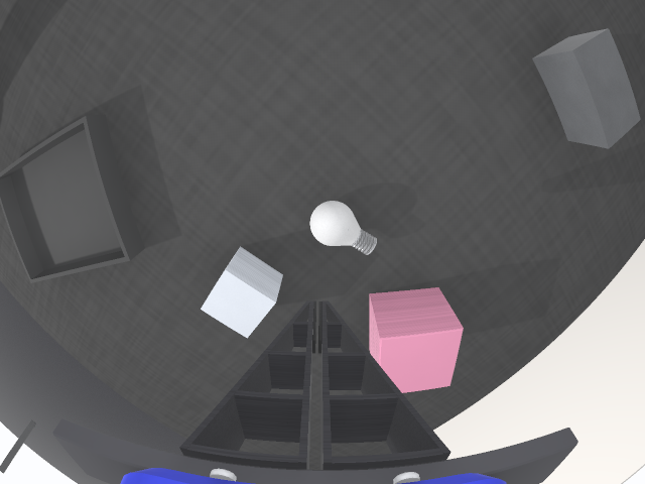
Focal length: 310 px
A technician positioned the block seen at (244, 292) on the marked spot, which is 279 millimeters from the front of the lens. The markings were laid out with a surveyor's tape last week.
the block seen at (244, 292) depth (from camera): 279 millimeters
